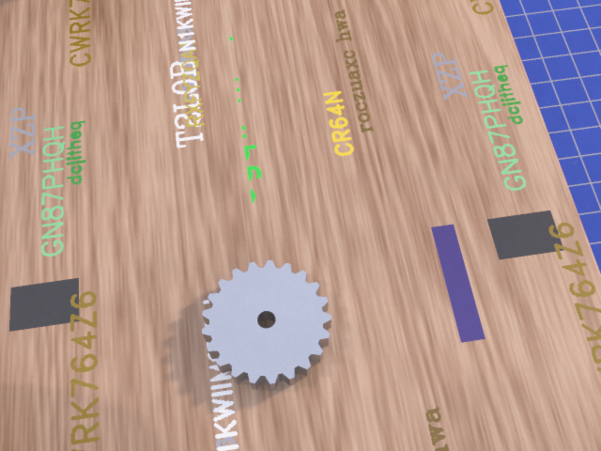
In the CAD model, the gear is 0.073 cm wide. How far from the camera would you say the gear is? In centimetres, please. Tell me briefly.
Its depth is about 28.8 cm.
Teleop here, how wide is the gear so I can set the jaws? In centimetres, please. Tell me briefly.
0.073 cm can't be right. It looks like about 5.1 cm.
